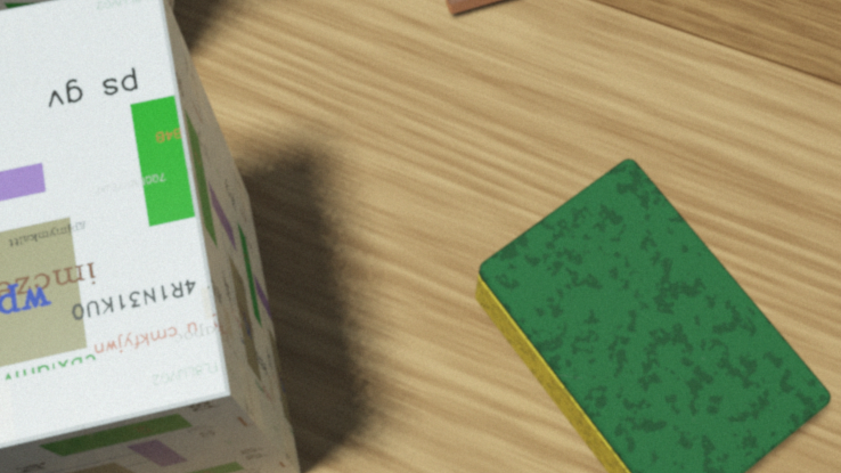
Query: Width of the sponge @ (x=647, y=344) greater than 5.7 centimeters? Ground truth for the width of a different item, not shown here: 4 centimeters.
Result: Yes
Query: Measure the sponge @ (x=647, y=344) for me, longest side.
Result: 9.7 centimeters
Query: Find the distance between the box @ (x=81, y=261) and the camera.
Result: 26.6 centimeters
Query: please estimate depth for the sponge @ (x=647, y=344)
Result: 38.7 centimeters
